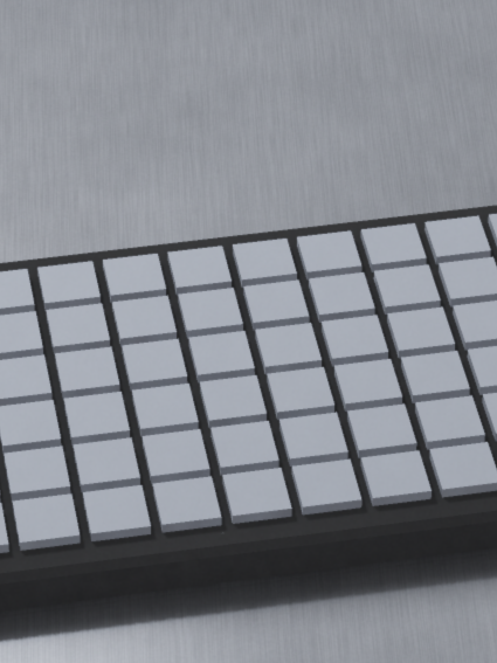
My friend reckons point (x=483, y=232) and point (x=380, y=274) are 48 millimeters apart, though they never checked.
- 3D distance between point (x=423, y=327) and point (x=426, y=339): 5 millimeters
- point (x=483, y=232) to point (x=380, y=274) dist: 36 millimeters
